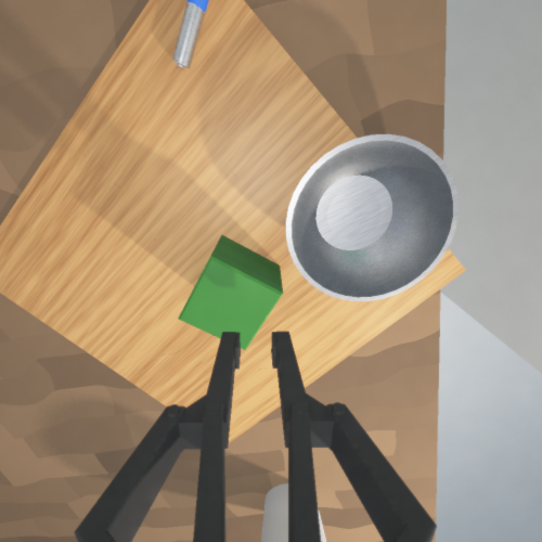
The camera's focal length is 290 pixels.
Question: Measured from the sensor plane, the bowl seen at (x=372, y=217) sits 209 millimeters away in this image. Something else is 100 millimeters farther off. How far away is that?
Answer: 309 millimeters.

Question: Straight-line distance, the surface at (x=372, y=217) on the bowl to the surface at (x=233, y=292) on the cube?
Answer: About 111 millimeters.

